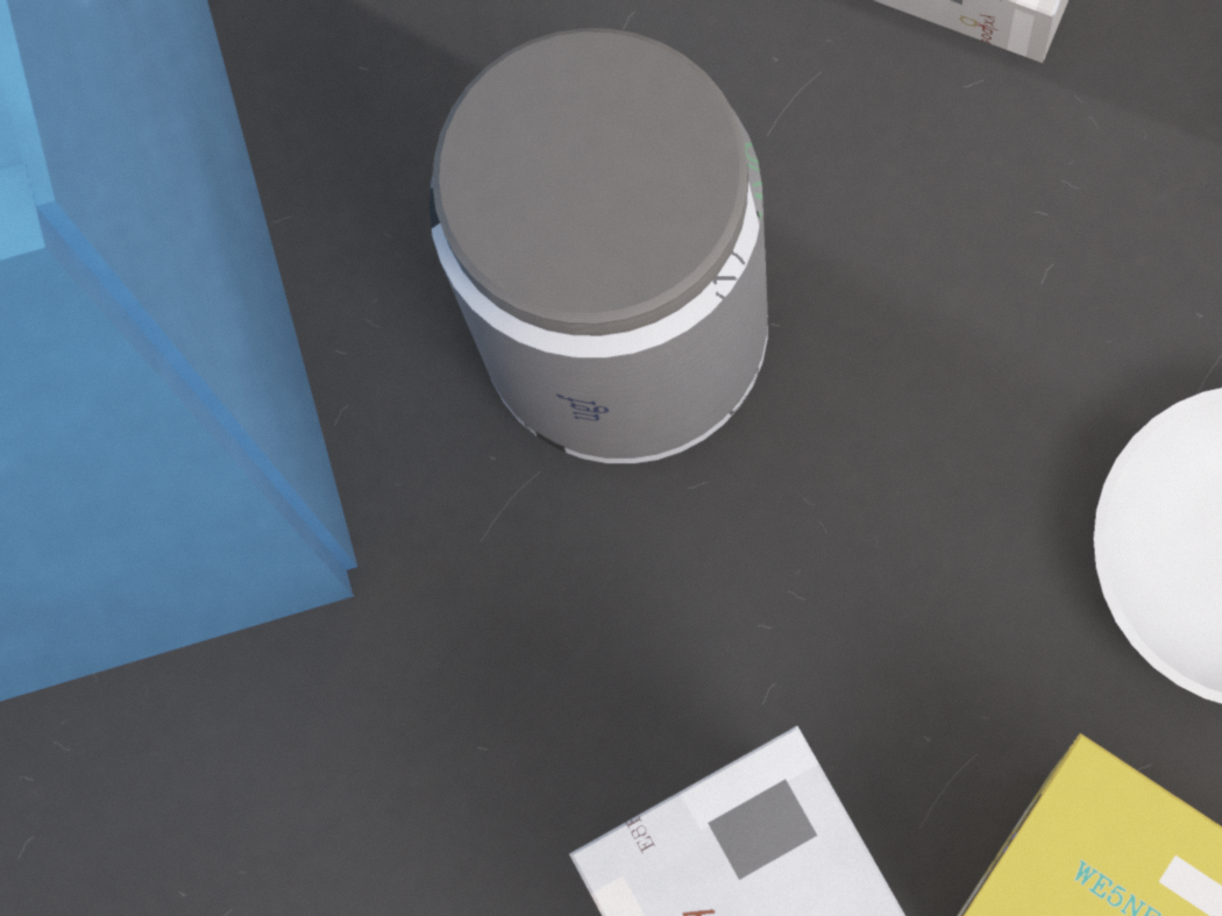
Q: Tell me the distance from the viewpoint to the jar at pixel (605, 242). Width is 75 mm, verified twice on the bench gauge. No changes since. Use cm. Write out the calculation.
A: Actual size ≈ 7.5 cm (as stated)
Edge pixels: (438, 253), (764, 238)
Apparent size = √((764 - 438)² + (253 - 238)²) = 326 px
Focal length ≈ 2420 px
Depth = focal length · actual size / apparent size = 2420 · 7.5 / 326 = 55.7 cm
